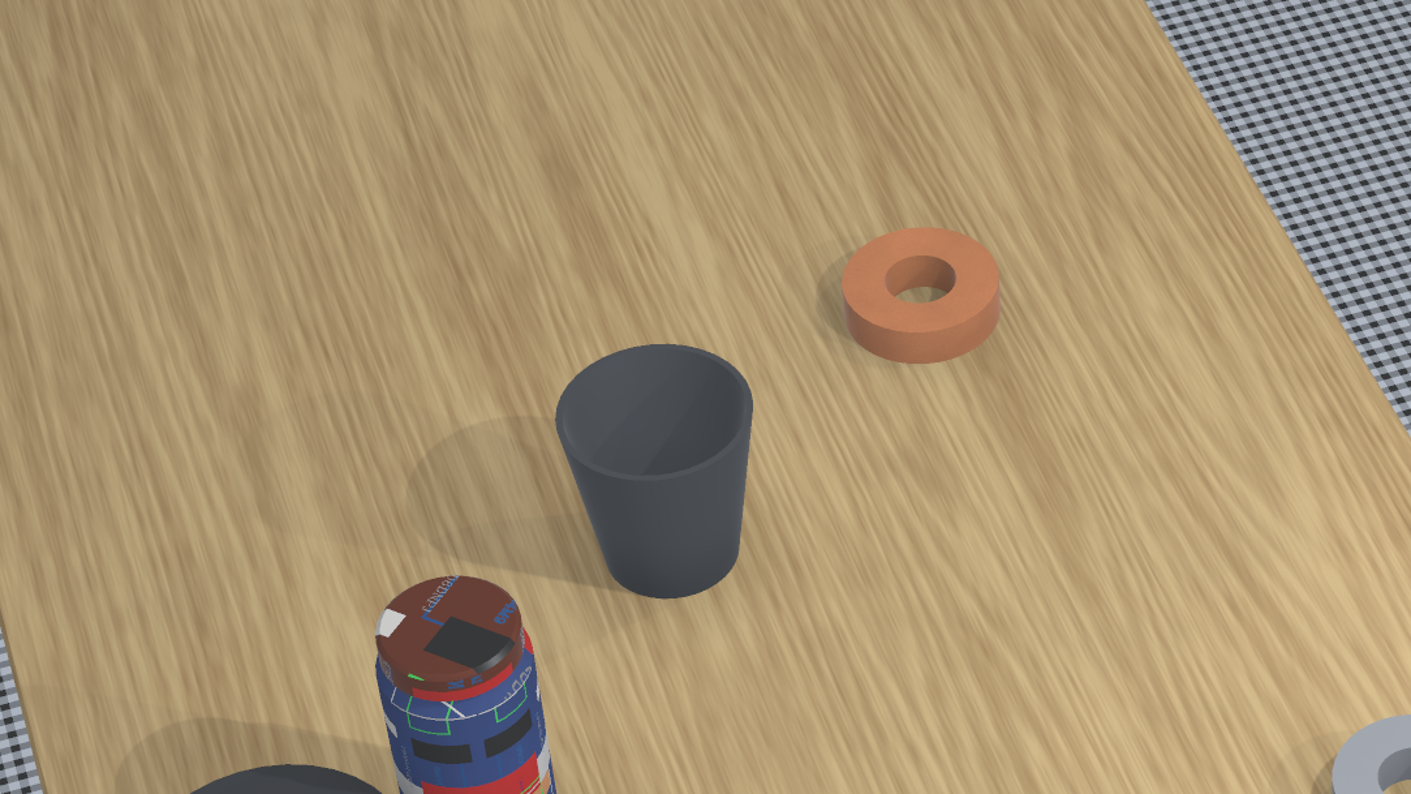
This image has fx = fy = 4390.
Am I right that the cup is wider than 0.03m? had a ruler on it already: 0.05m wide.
yes

